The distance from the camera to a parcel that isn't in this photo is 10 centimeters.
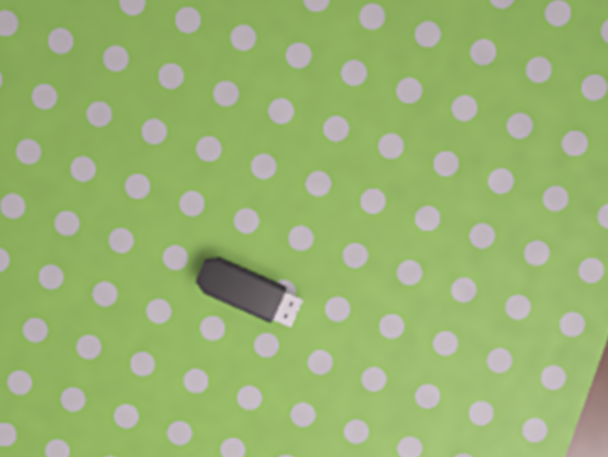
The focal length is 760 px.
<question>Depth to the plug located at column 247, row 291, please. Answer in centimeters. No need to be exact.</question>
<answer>36</answer>
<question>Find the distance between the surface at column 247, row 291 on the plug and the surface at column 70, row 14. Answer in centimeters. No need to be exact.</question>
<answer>15</answer>
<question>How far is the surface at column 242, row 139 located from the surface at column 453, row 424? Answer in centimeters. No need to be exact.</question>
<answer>17</answer>
